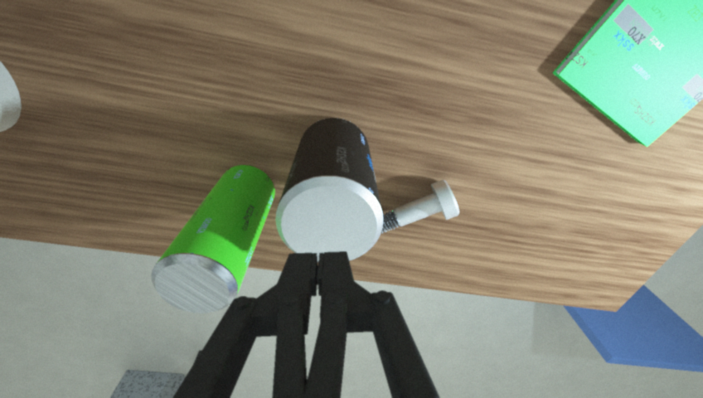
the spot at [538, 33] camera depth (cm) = 24
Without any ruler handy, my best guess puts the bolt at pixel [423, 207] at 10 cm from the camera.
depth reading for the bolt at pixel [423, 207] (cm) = 29
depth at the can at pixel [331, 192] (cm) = 17
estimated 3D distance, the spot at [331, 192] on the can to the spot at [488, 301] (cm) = 146
